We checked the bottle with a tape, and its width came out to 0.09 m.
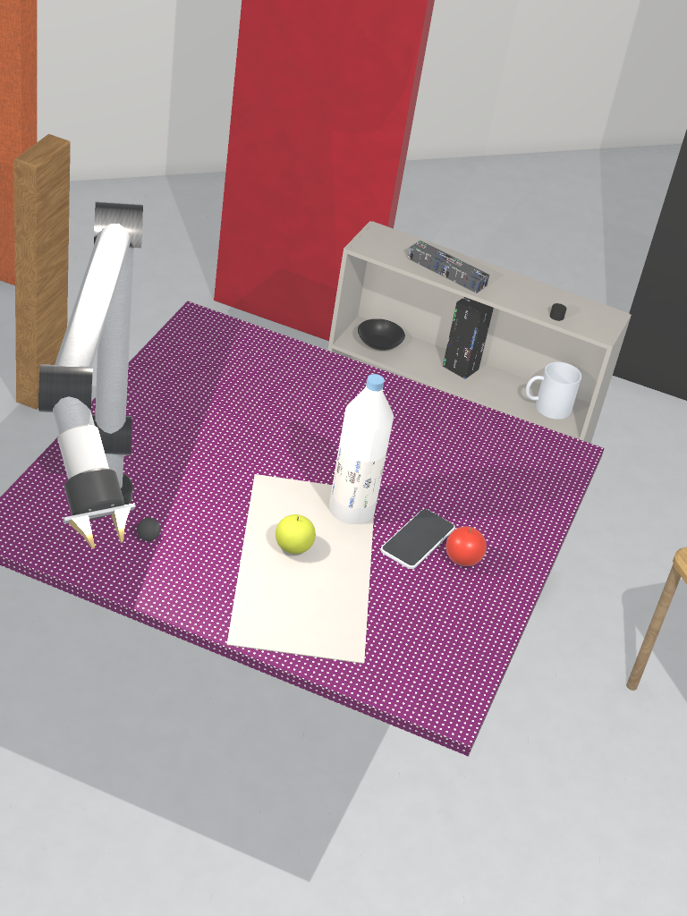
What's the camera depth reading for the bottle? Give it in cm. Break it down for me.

Physical span ≈ 9.0 cm (your figure)
Endpoints: (339, 444), (386, 453)
Span in the image = √((386 - 339)² + (453 - 444)²) = 48 px
Focal length ≈ 1470 px
Depth = focal length · physical span / span in the image = 1470 · 9.0 / 48 = 275.6 cm
